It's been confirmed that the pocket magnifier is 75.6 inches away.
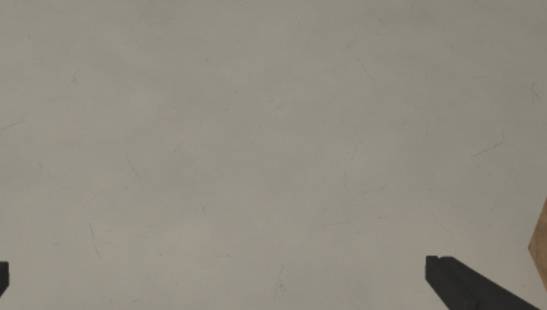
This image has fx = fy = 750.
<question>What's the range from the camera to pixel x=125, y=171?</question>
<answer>12.9 inches from the camera.</answer>
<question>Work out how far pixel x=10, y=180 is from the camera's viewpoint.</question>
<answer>Close to 12.8 inches.</answer>
